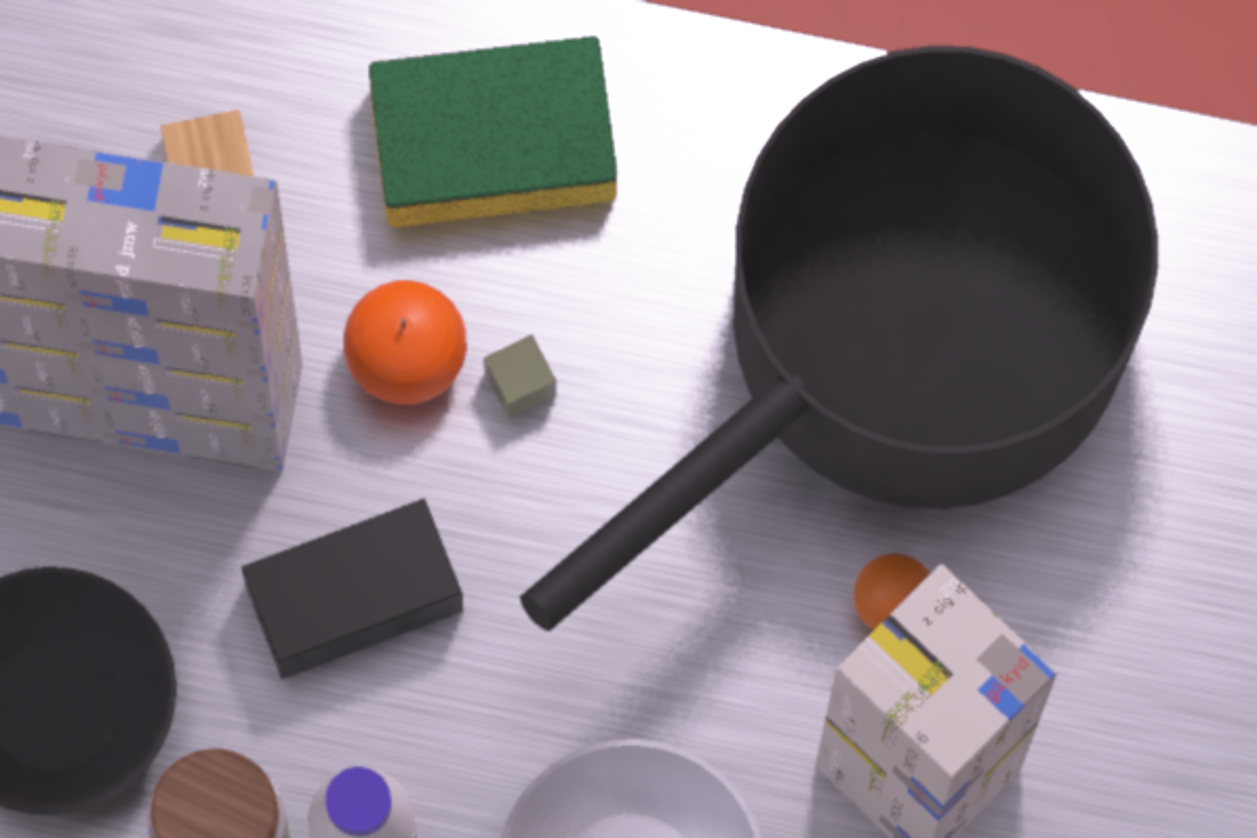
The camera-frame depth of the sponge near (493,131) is 2.89 metres.
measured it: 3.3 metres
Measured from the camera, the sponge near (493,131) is 3.3 metres away.
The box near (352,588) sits 3.25 metres from the camera.
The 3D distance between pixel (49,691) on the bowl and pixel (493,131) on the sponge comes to 0.4 metres.
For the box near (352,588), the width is 0.06 metres.
